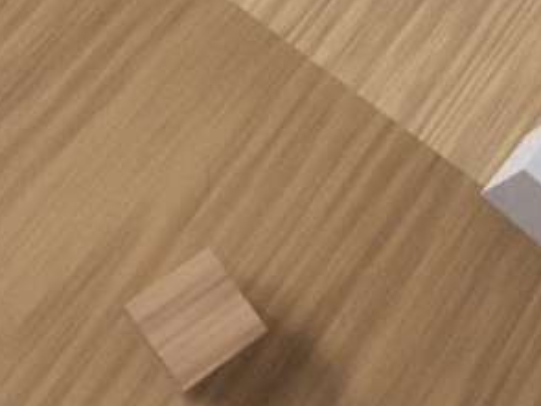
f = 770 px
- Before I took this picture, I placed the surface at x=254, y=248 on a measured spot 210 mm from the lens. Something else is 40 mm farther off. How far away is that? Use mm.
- 250 mm
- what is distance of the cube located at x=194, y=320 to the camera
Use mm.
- 178 mm
